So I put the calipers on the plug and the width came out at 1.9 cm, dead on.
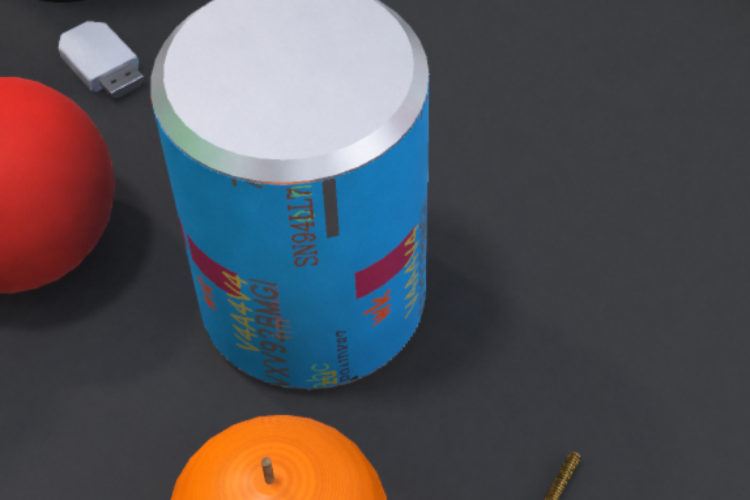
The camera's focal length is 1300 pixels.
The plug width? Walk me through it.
Actual size = 1.9 cm (as stated)
So the width is 1.9 cm.
